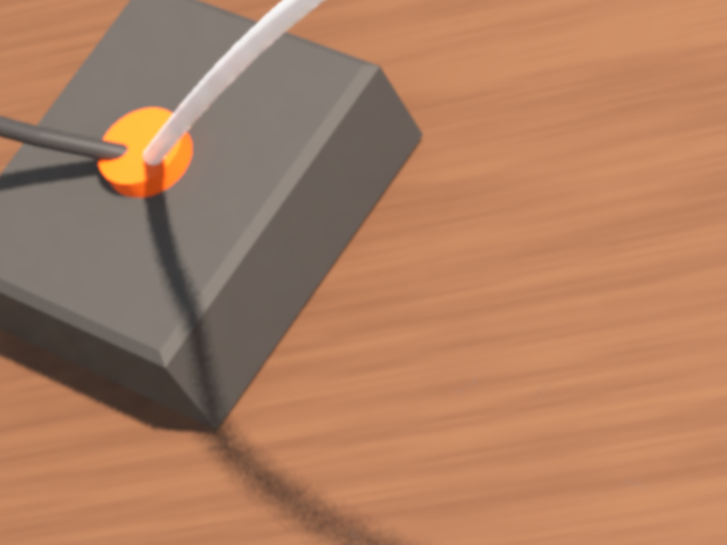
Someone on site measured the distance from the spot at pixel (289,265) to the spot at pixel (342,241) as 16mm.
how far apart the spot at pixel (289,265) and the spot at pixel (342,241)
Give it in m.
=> Based on your figure, 0.016 meters.
